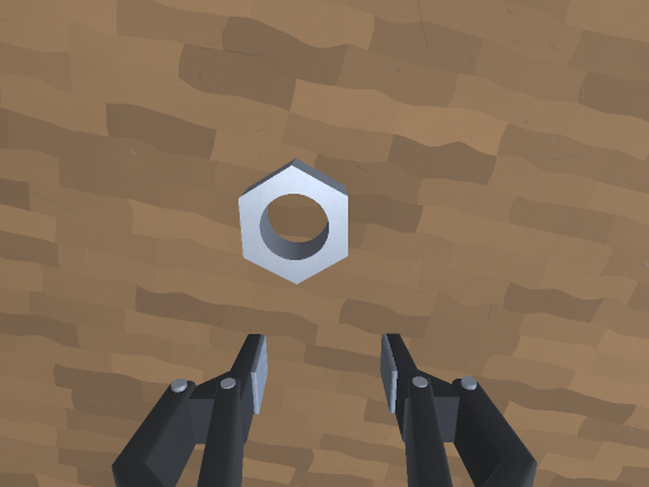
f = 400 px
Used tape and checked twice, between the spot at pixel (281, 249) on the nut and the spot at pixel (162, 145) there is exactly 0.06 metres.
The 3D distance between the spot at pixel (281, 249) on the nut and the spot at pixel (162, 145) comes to 0.06 metres.
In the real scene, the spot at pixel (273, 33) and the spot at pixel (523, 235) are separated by 0.12 metres, point to point.
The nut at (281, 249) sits 0.15 metres from the camera.
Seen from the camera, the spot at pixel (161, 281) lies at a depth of 0.17 metres.
